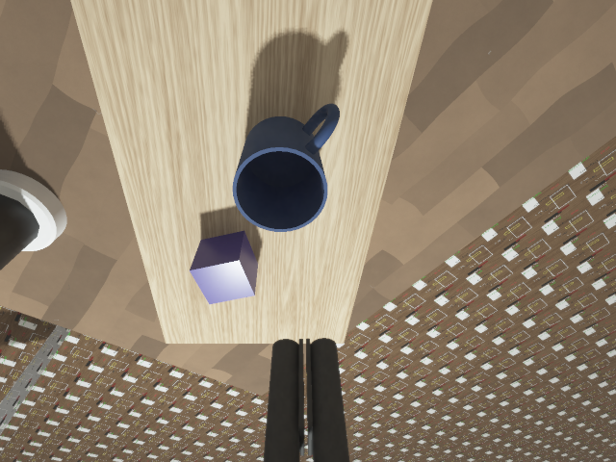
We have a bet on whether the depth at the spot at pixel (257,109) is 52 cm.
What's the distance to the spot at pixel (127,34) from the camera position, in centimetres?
25.1
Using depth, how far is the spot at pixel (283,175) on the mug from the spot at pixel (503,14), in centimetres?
23.9
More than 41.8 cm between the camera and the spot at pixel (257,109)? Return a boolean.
false
